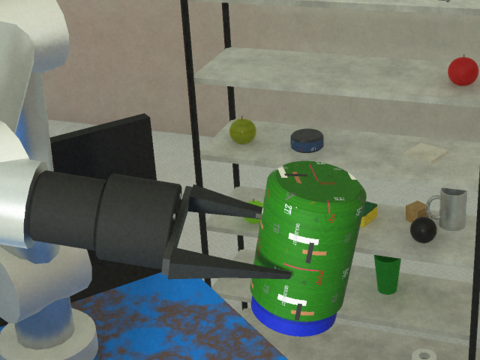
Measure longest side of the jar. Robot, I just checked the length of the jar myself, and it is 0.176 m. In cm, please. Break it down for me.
True size = 17.6 cm (your figure)
Answer: 17.6 cm
